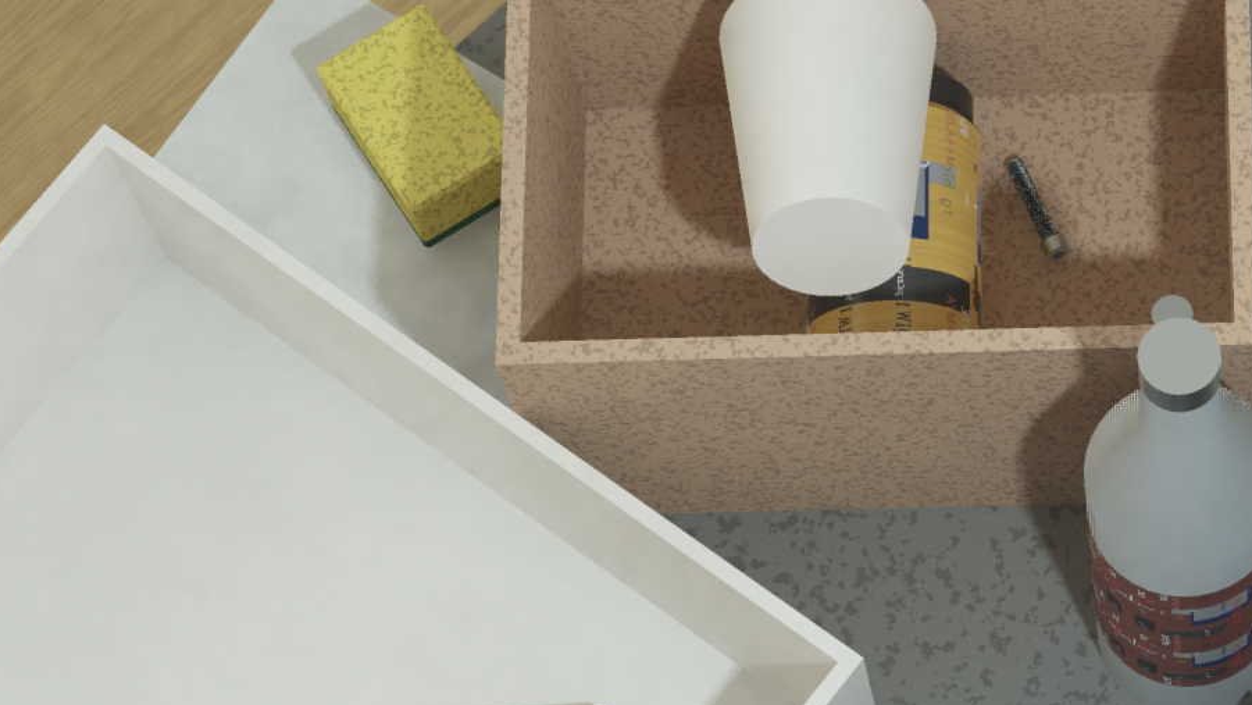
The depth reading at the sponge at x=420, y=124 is 2.01 m.
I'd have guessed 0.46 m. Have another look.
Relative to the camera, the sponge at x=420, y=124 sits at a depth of 2.01 m.
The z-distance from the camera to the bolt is 2.01 m.
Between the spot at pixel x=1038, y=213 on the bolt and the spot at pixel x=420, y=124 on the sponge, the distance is 0.27 m.
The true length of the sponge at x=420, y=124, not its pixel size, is 0.09 m.
